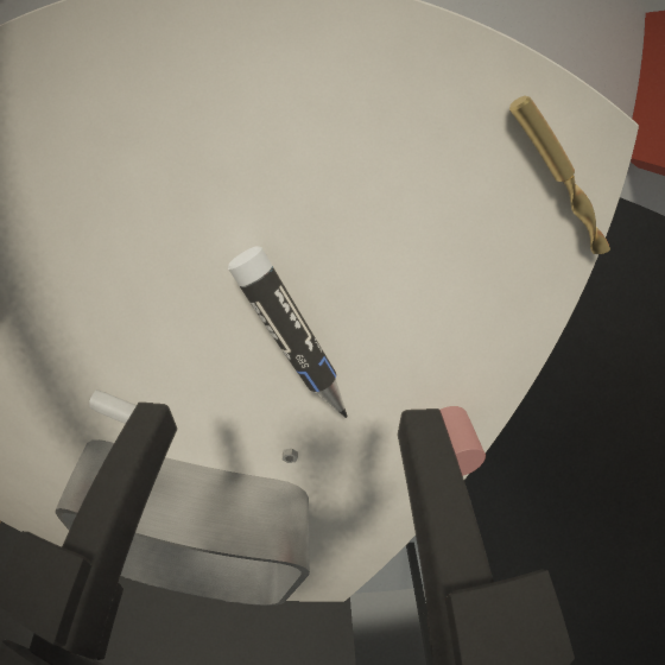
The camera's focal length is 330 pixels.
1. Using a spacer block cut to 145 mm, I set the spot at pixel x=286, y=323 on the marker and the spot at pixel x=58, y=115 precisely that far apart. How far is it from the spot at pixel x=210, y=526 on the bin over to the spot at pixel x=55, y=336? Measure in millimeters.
151 mm.
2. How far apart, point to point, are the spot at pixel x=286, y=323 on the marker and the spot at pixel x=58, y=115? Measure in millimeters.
145 mm.
